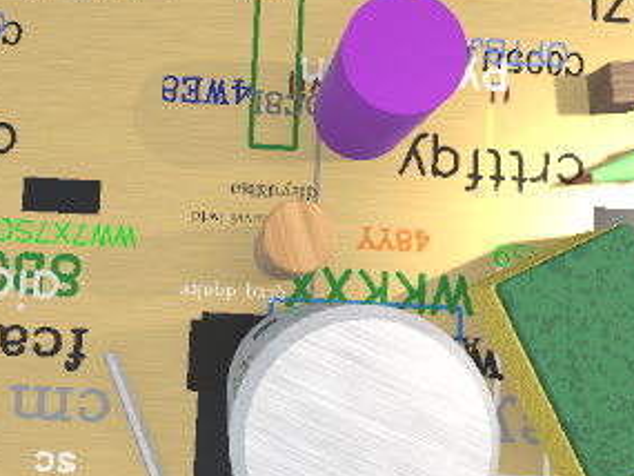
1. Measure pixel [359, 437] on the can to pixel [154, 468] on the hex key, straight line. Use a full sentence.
Measured in 3D, the distance from pixel [359, 437] on the can to pixel [154, 468] on the hex key is 12.9 centimetres.
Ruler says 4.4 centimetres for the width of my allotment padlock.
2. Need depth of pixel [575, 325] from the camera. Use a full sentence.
The scene depth at pixel [575, 325] is 25.9 centimetres.
